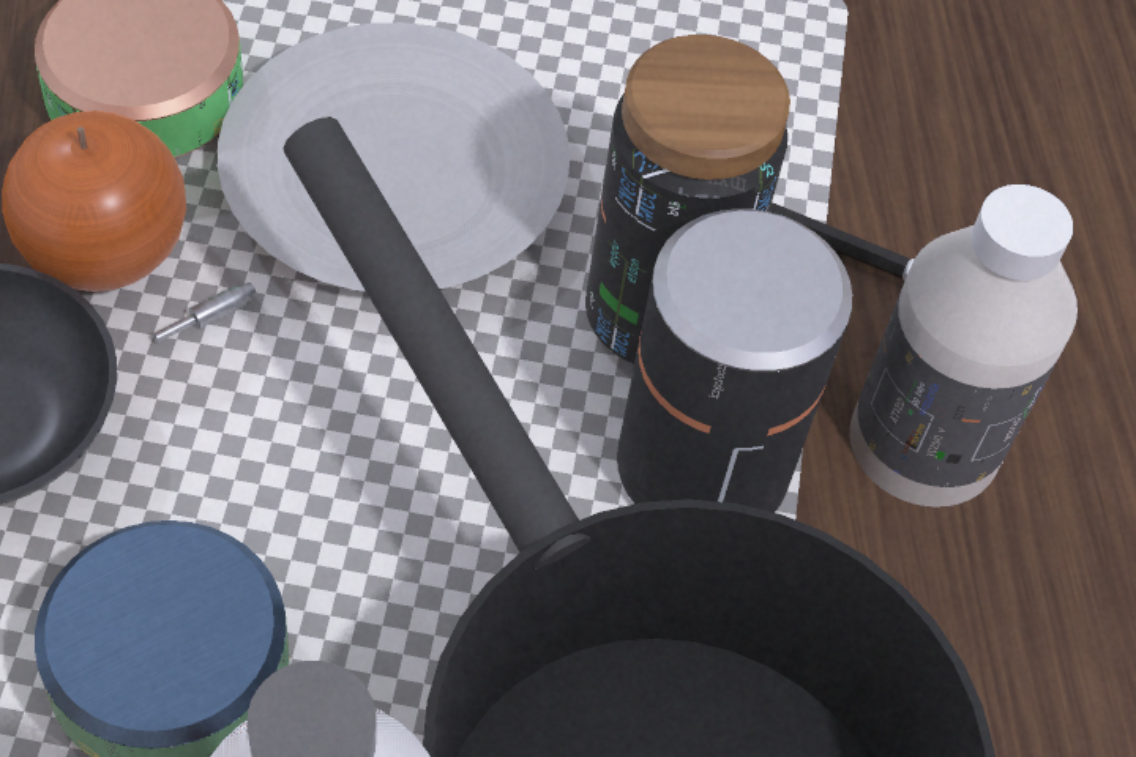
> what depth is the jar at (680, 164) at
639 mm
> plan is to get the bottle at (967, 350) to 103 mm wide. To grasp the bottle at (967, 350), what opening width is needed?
56 mm
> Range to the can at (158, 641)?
633 mm
